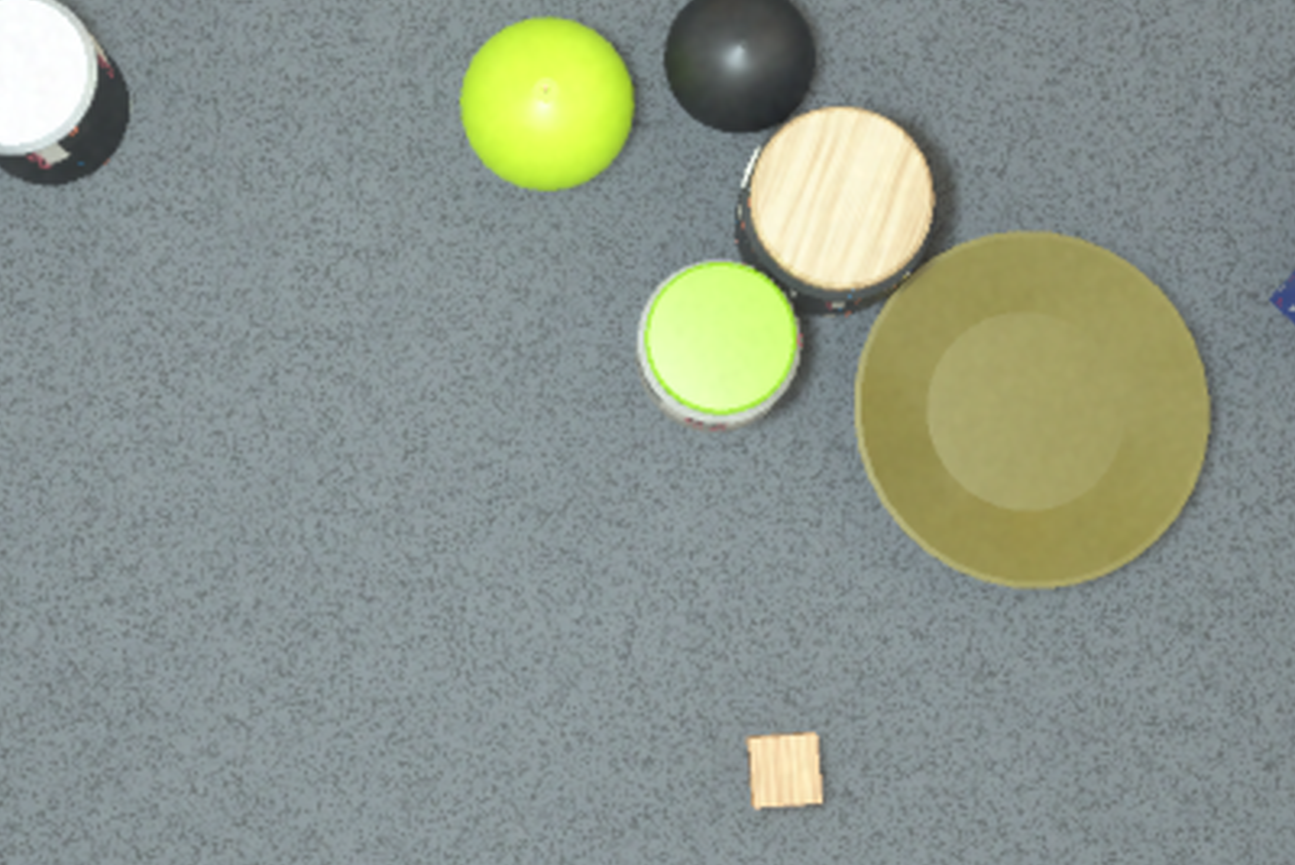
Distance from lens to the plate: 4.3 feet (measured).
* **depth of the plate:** 4.3 feet
